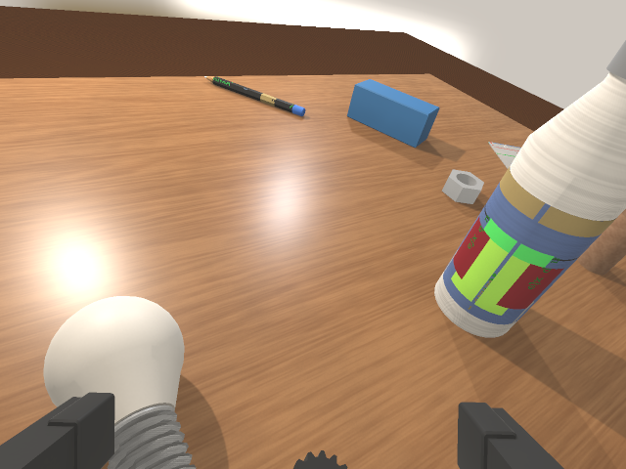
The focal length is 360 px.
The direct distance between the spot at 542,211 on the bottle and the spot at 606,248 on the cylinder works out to 17.4 cm.
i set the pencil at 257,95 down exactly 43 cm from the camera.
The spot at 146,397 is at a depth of 13 cm.
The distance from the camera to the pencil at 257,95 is 43 cm.
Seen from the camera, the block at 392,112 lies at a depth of 41.2 cm.
